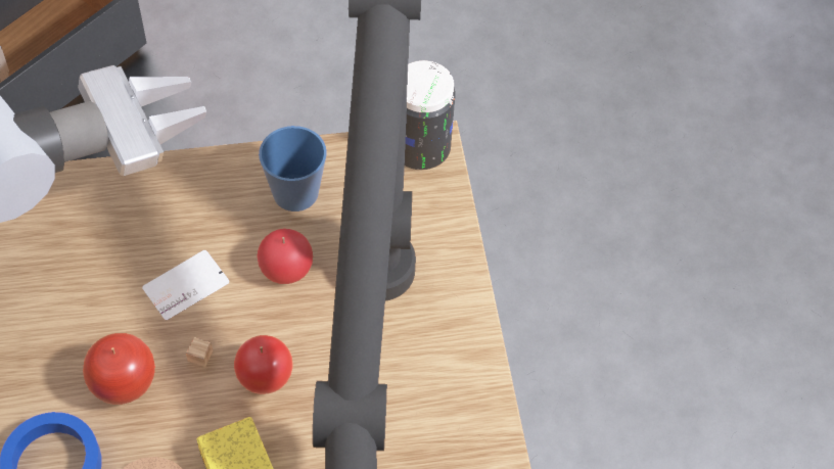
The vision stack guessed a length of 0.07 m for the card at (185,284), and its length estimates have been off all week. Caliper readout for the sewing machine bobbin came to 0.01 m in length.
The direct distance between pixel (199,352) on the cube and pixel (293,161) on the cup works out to 0.27 m.
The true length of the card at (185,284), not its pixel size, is 0.08 m.
